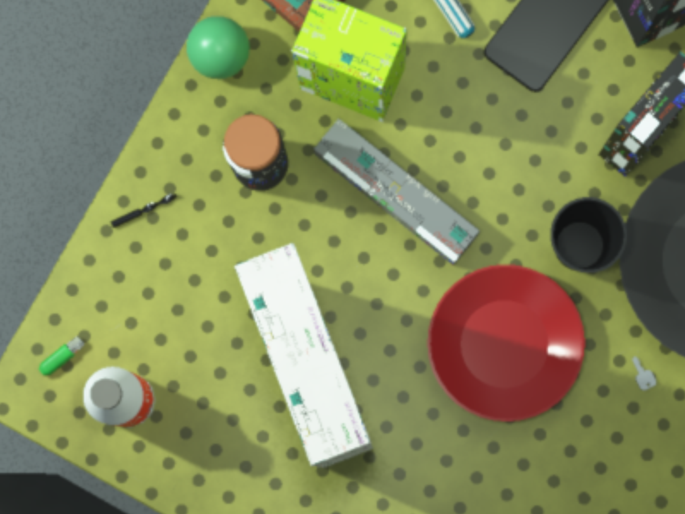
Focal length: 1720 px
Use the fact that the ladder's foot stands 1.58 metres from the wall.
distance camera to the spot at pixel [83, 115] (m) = 2.62
